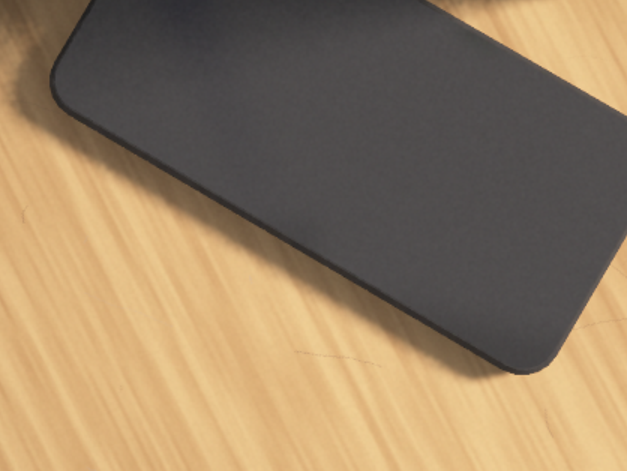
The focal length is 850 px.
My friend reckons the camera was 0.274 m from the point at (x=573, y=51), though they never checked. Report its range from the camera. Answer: 0.234 m.
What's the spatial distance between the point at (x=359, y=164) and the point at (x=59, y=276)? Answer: 0.086 m.
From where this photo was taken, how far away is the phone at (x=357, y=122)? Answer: 0.224 m.
